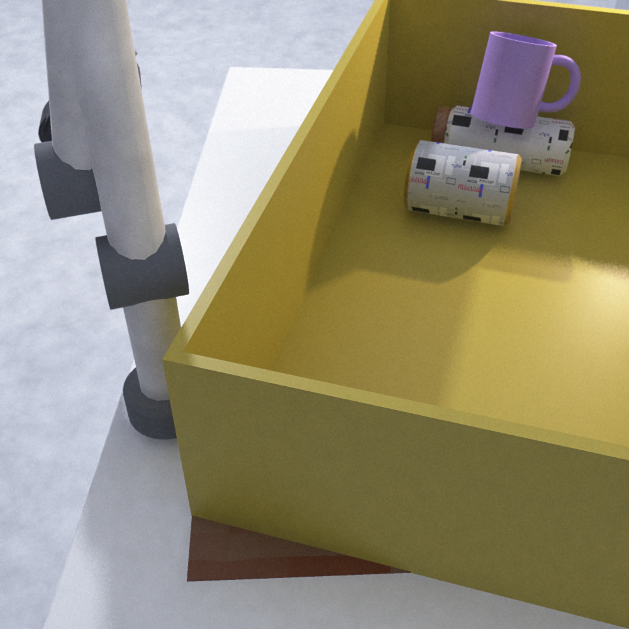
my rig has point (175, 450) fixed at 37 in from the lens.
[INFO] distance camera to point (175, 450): 37 in
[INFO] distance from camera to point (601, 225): 48 in
